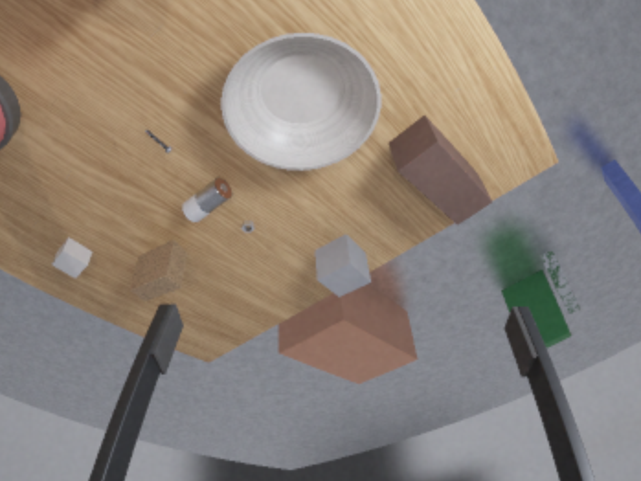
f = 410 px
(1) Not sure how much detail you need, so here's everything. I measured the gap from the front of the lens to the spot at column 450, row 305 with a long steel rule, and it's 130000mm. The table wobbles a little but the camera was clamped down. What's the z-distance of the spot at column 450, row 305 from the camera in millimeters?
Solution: Roughly 2338mm. The 130000mm figure must have the wrong number or unit.
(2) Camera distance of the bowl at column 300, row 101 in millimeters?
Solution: ~349mm
